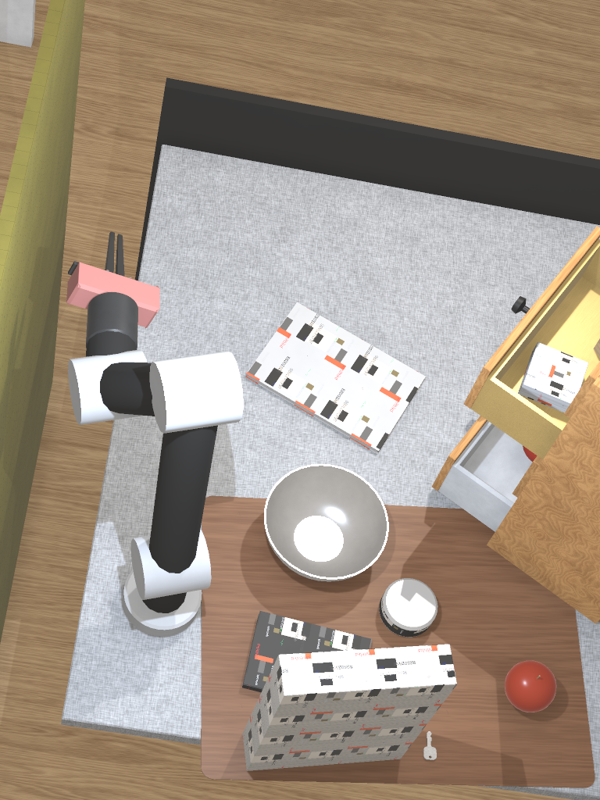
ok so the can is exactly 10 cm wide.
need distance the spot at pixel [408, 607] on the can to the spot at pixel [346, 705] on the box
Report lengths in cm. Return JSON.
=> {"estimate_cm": 43}
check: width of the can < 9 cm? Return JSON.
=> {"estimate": false}
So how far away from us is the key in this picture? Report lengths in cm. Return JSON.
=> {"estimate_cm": 281}
